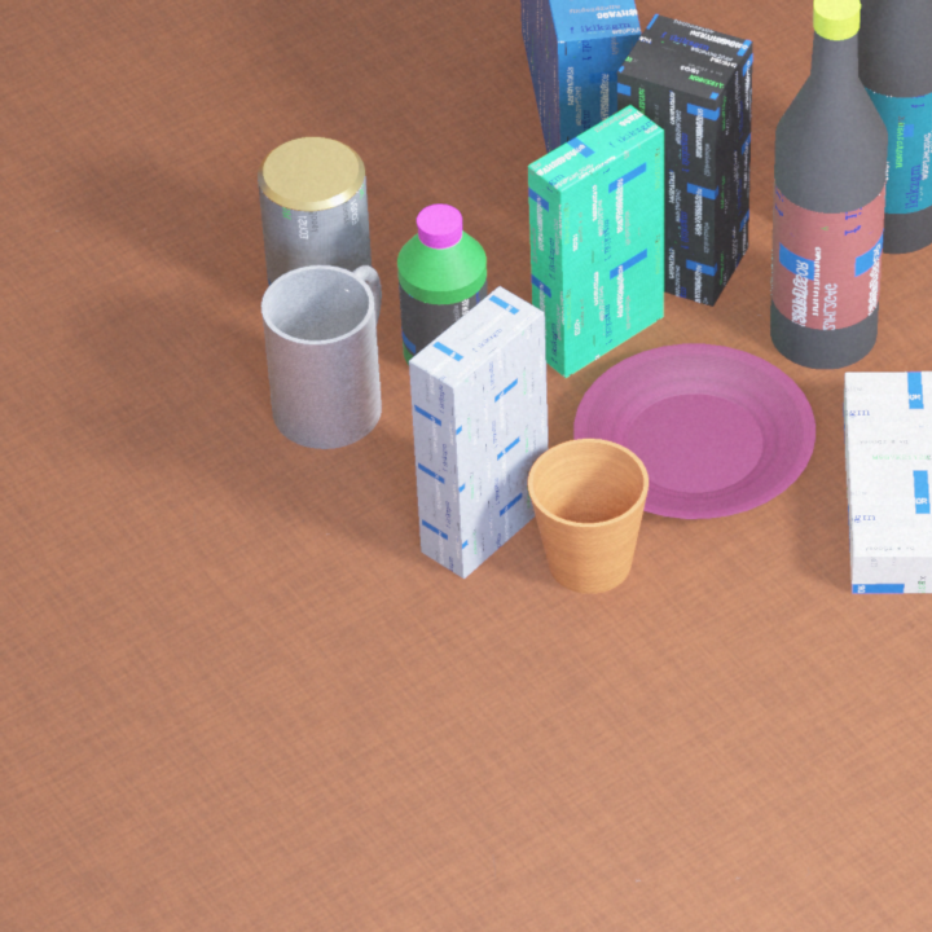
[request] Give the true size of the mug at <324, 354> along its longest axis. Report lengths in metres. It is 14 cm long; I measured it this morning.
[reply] 0.14 metres
